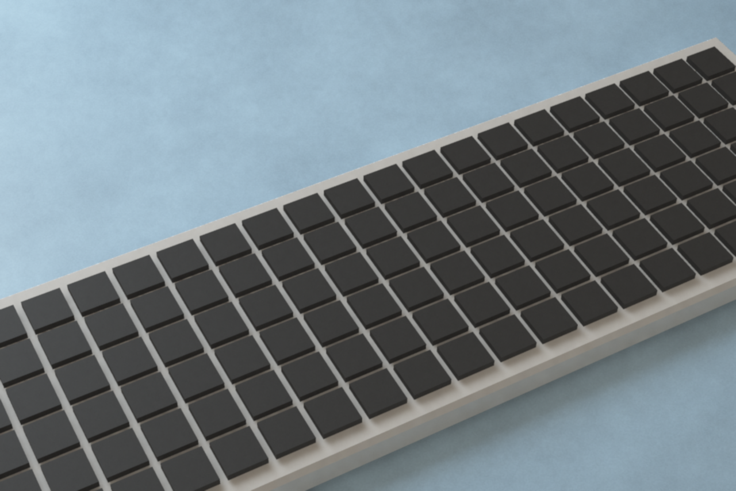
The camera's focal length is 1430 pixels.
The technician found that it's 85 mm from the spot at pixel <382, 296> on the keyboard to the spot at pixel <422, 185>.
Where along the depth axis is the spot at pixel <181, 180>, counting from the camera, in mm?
The depth is 818 mm.
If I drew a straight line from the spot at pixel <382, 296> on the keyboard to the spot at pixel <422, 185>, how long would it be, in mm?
85 mm, going by the figure you gave.
